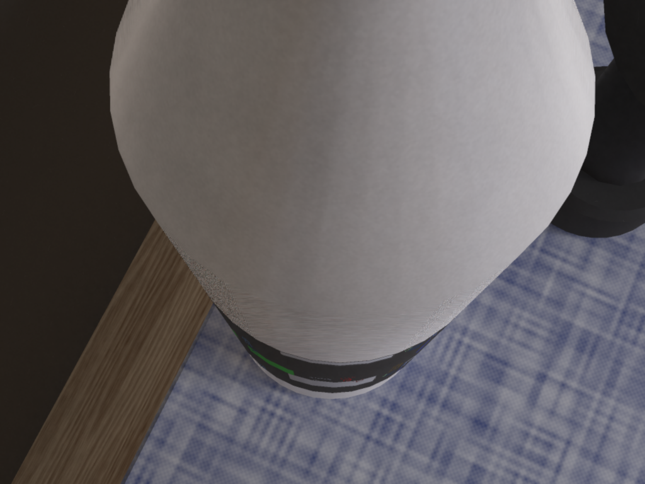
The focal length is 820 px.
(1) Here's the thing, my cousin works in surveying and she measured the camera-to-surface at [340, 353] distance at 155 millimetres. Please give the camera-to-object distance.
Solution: 155 millimetres
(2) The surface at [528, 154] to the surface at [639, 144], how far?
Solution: 164 millimetres
